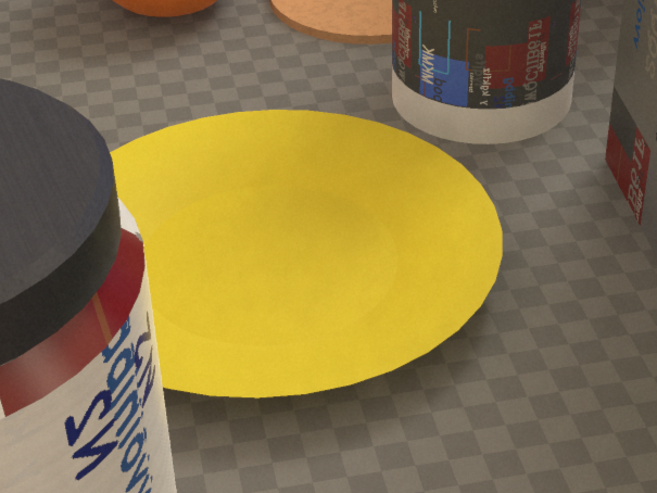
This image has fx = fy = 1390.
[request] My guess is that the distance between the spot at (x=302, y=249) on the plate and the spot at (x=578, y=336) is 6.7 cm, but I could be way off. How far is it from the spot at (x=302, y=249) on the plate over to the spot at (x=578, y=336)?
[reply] Somewhere around 9.4 cm.
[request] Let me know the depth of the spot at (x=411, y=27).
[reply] The camera is 49.3 cm from the spot at (x=411, y=27).
